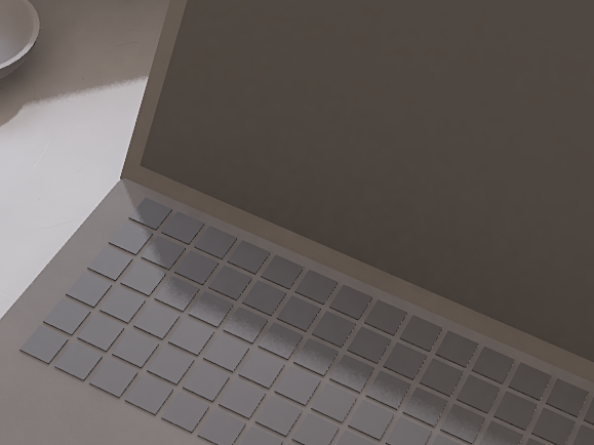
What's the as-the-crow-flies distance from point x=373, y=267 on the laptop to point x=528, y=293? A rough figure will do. 8 cm
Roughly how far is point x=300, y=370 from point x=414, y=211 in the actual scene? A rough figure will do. 10 cm
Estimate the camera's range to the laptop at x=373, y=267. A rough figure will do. 68 cm
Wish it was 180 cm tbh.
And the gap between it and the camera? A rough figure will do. 68 cm
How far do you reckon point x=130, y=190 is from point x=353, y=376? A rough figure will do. 16 cm
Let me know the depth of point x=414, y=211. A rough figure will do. 66 cm
